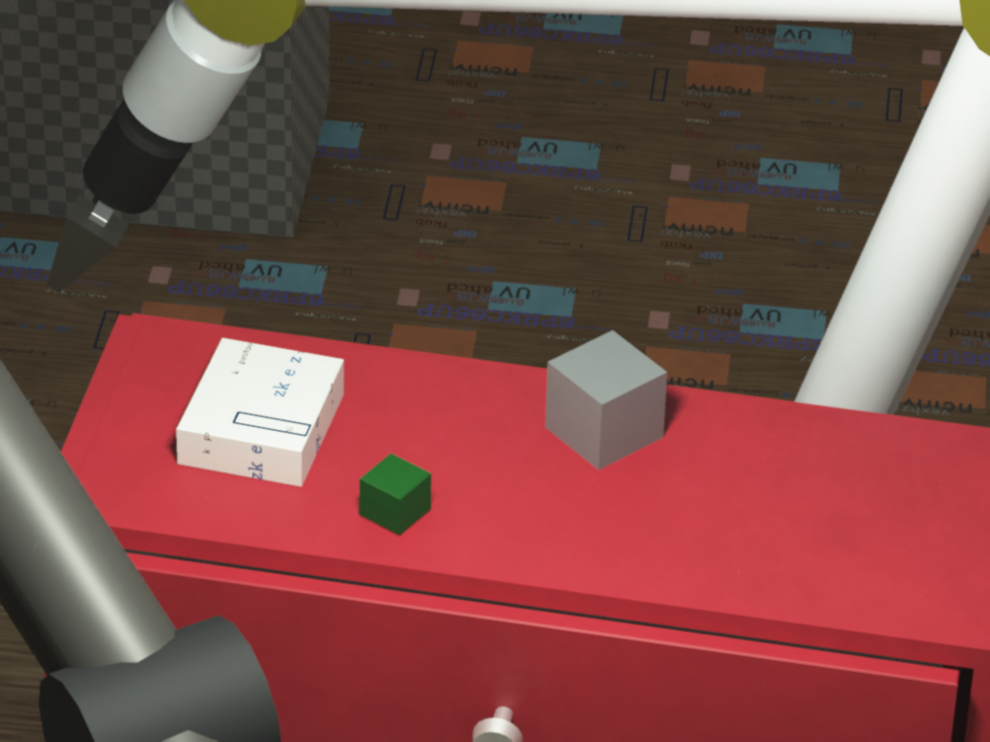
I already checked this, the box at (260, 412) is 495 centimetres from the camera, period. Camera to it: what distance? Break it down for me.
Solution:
Depth = 495.0 cm (given)
Answer: 495.0 cm
